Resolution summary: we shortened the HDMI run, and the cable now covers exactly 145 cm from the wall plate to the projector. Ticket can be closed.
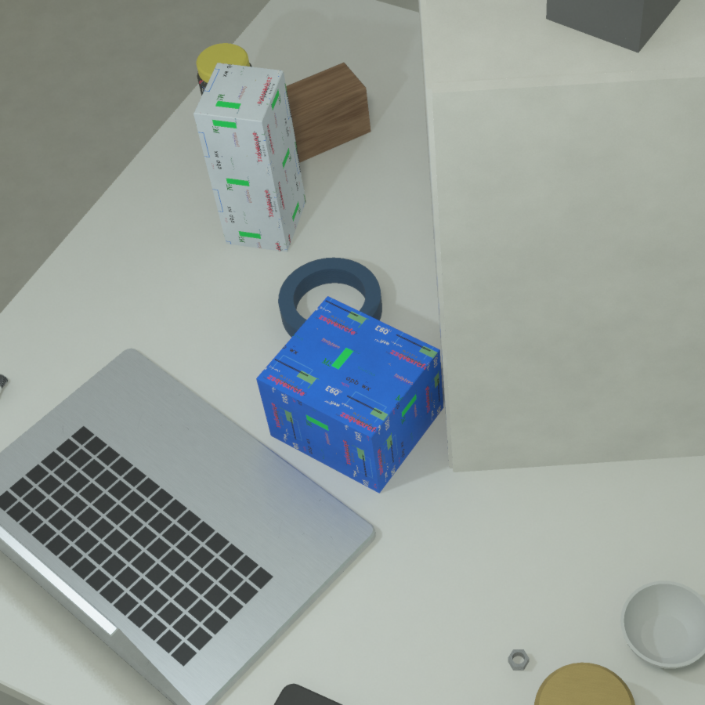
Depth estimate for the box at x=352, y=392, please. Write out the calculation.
Real span ≈ 16.4 cm
Edges: (279, 352), (426, 430)
Apparent span = √((426 − 279)² + (430 − 352)²) = 166 px
Focal length ≈ 1300 px
Distance = focal length × real span / apparent span = 1300 × 16.4 / 166 = 128.4 cm
